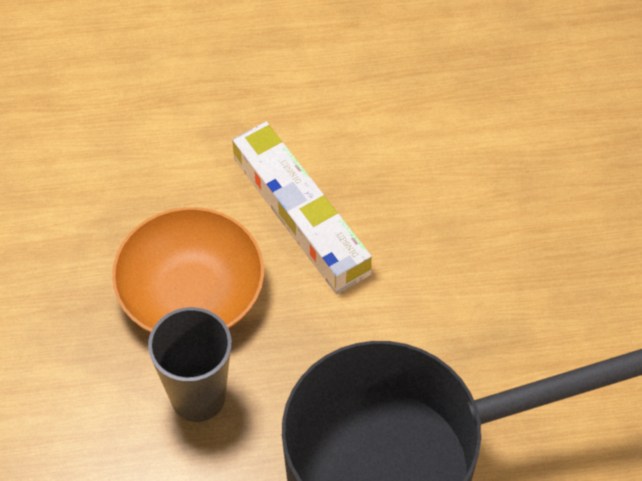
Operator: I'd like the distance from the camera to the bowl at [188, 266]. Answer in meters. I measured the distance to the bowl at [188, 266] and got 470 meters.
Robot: That 470 meters doesn't fit this picture. I'd estimate 1.57 meters.
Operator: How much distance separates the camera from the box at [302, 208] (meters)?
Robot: About 1.56 meters from the camera.
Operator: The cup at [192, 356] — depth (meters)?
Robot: Depth: 1.48 meters.
